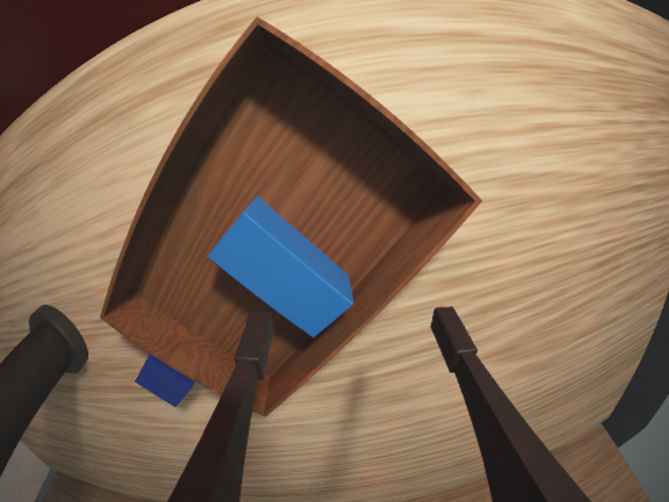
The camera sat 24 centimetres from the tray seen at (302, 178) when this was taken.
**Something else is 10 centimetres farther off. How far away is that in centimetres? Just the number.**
34

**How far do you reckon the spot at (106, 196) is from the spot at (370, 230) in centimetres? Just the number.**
25.8

